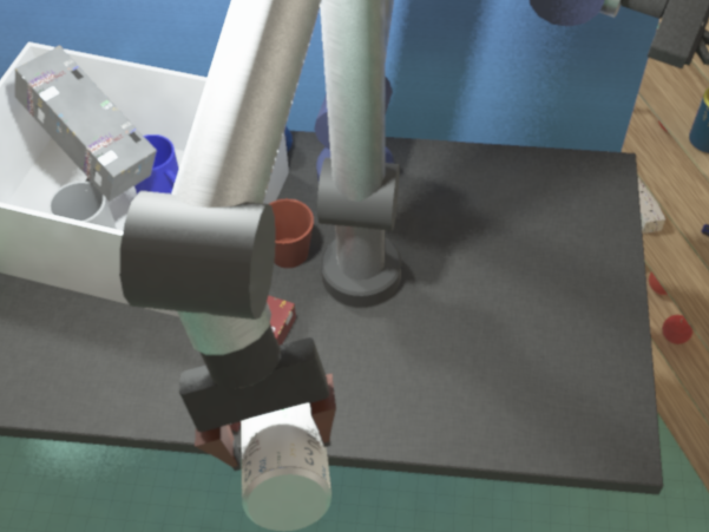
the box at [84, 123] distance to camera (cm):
132.5
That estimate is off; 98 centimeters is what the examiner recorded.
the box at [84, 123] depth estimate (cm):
98
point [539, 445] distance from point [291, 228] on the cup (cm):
35.2
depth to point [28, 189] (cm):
112.1
